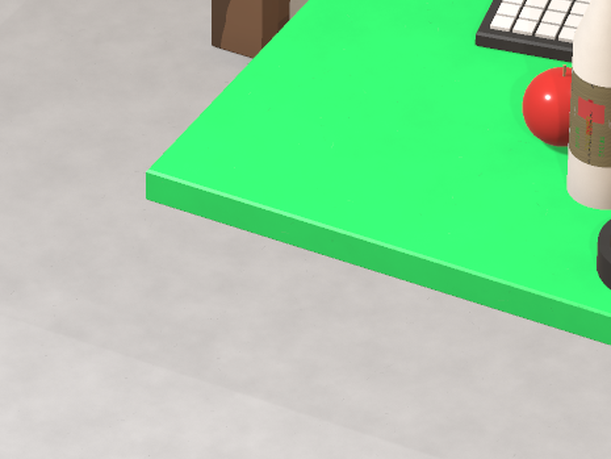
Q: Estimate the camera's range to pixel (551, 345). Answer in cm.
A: 561cm.
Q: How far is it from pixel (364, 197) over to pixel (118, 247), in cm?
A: Approximately 153cm.
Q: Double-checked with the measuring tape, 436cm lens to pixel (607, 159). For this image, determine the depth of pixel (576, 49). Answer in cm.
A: Depth: 432cm.
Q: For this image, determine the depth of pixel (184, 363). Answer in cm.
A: 580cm.
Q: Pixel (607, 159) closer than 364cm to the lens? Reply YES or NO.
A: NO.
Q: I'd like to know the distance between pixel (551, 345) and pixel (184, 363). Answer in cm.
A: I get 39cm.
